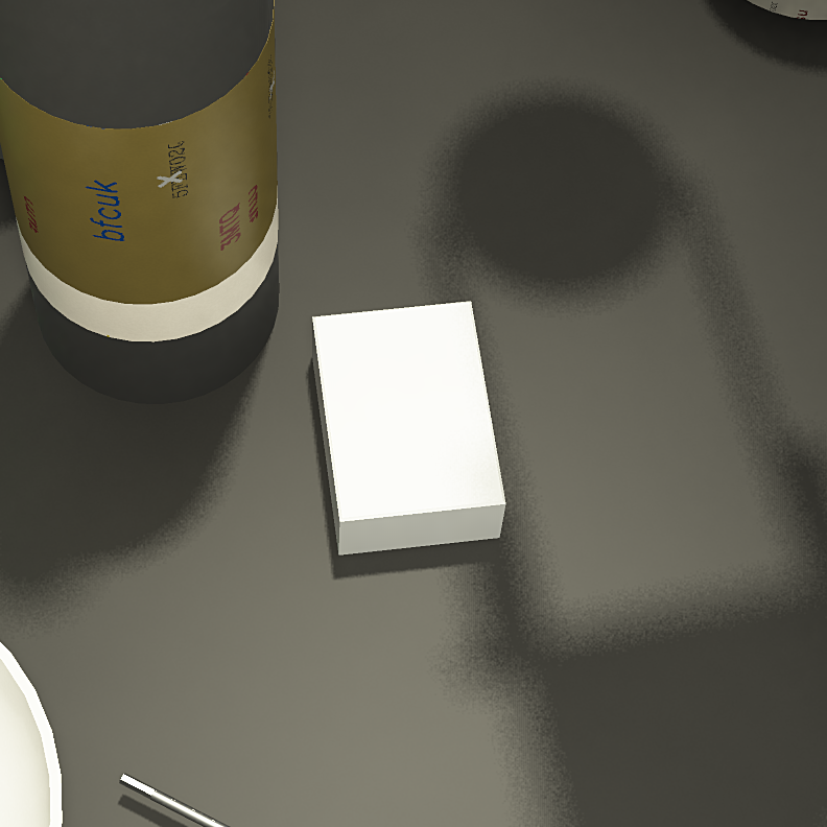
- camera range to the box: 675 millimeters
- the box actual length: 71 millimeters
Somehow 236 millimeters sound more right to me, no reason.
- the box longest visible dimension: 71 millimeters
